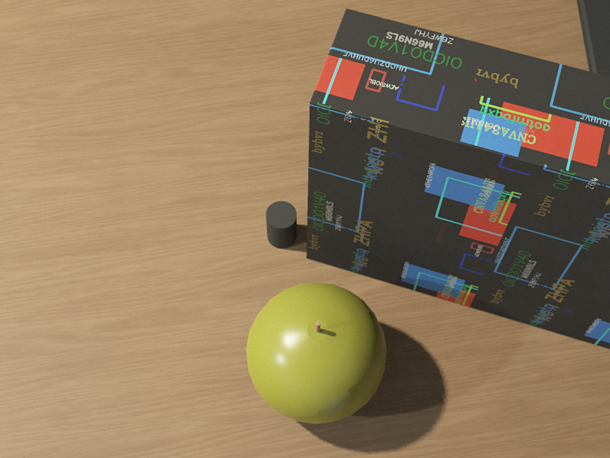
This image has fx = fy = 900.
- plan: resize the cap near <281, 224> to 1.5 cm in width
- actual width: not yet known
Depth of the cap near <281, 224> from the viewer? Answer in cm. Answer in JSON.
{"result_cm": 54.6}
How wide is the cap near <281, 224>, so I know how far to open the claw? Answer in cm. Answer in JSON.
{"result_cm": 1.8}
